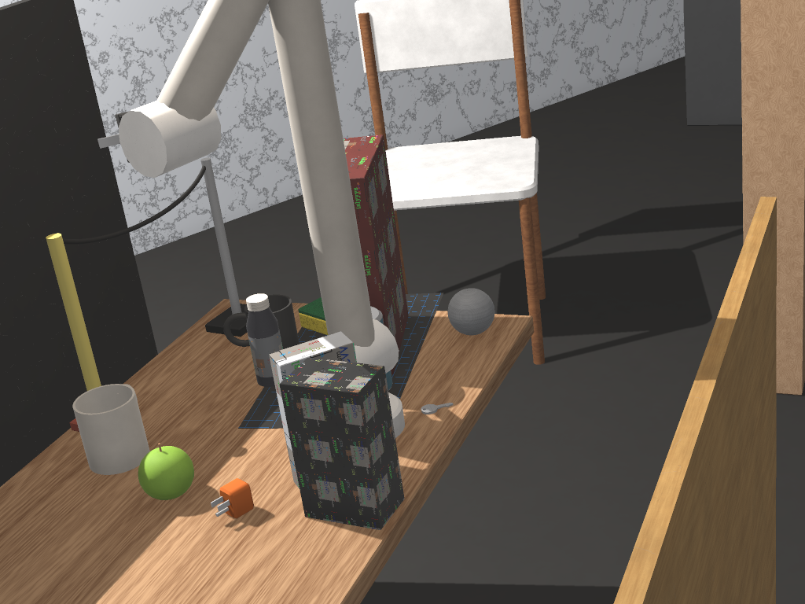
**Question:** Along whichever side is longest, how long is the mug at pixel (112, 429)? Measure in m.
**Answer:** Around 0.12 metres.

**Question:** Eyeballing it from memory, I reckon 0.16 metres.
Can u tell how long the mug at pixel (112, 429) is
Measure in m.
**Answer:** Around 0.12 metres.

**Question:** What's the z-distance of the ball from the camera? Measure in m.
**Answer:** Around 1.66 metres.

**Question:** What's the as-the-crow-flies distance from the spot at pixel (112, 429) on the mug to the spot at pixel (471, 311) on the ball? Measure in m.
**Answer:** Around 0.52 metres.

